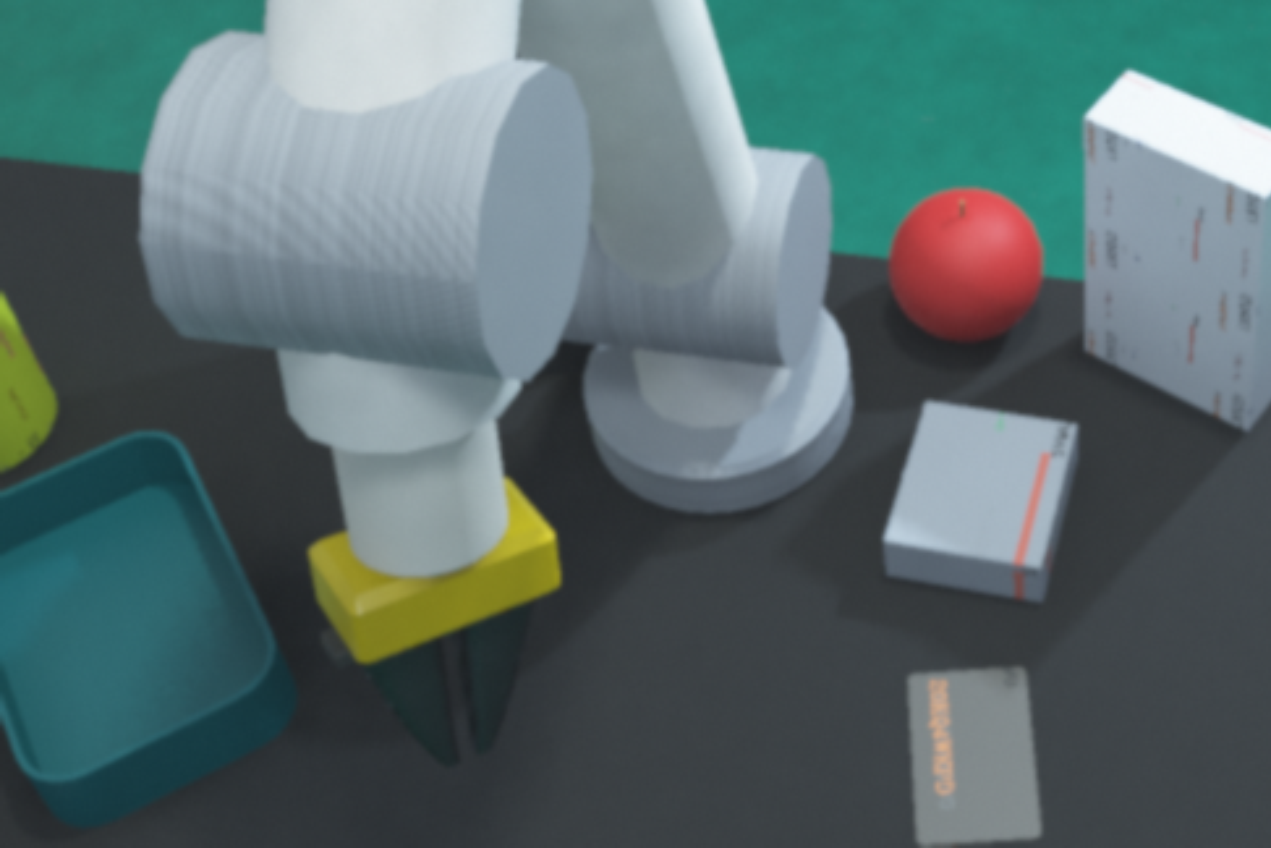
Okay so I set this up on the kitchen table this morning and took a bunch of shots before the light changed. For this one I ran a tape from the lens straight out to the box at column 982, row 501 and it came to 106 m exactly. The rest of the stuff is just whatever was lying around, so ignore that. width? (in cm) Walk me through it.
106 m can't be right, so I'll go by the picture.
Distance ≈ 106.4 cm
Edges: (899, 484), (1064, 514)
Size in pixels = √((1064 − 899)² + (514 − 484)²) = 168 px
Focal length ≈ 2250 px
Real size = distance × size in pixels / focal length = 106.4 × 168 / 2250 = 7.9 cm
